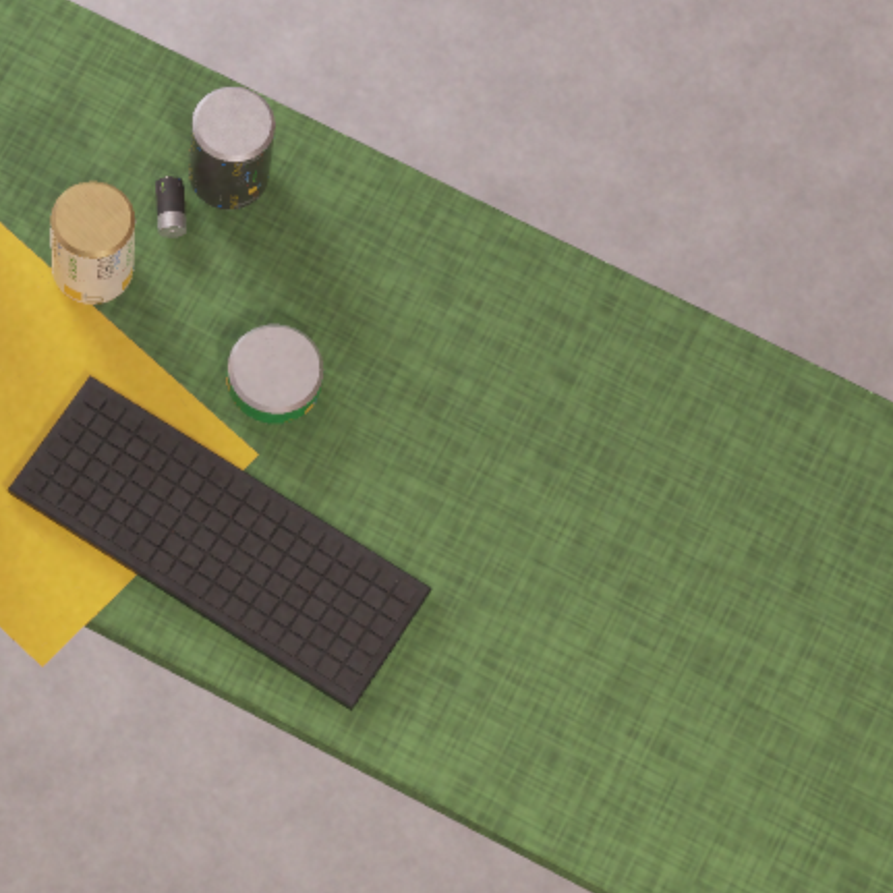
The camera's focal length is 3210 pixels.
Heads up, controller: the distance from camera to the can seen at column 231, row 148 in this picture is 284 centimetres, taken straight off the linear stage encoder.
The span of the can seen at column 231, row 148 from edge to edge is 7 centimetres.
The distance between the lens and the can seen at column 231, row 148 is 284 centimetres.
